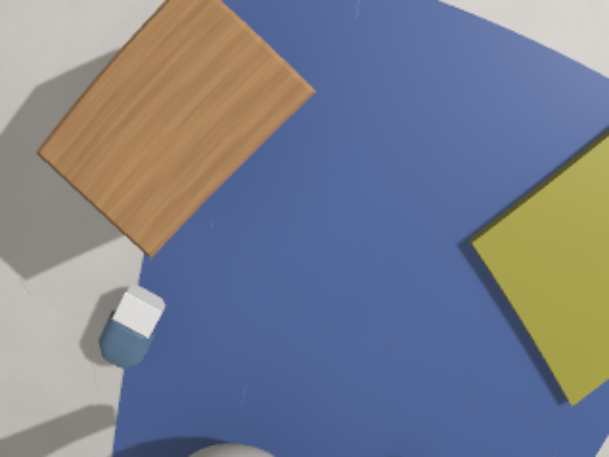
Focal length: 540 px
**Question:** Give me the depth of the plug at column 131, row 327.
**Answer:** The distance between the lens and the plug at column 131, row 327 is 201 mm.

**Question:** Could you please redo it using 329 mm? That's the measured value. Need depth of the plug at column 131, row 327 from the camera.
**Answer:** Measured from the camera, the plug at column 131, row 327 is 329 mm away.

